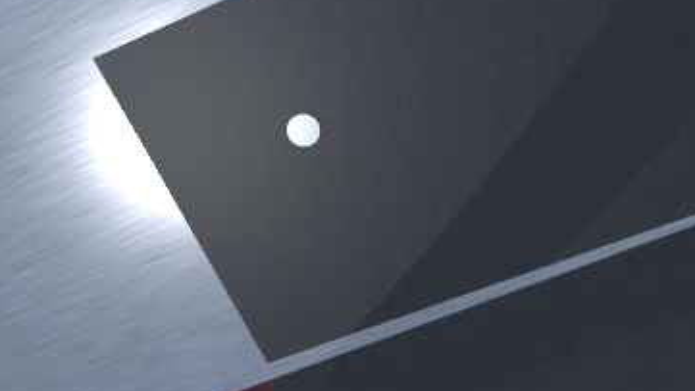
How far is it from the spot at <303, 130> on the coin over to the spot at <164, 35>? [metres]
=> Between the spot at <303, 130> on the coin and the spot at <164, 35>, the distance is 0.089 meters.
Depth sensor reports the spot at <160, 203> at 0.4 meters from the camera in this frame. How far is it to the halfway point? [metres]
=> Going by the figure you gave, it's 0.2 meters.
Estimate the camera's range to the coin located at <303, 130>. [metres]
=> In camera coordinates, the coin located at <303, 130> has a depth of 0.38 meters.
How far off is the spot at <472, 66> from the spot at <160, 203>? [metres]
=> The spot at <160, 203> and the spot at <472, 66> are 0.202 meters apart.
